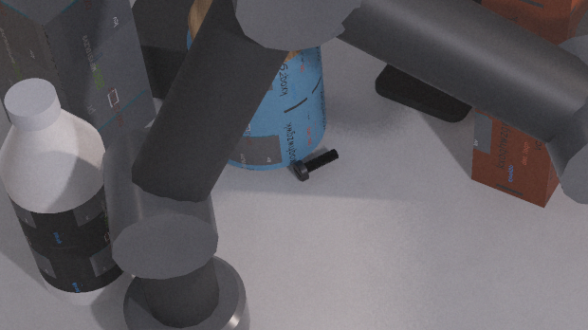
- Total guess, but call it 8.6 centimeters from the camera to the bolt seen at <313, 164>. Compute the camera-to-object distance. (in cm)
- Around 89.5 centimeters.
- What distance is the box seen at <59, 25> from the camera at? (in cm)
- Around 81.5 centimeters.
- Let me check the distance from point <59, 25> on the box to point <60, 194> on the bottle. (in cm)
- Around 12.2 centimeters.
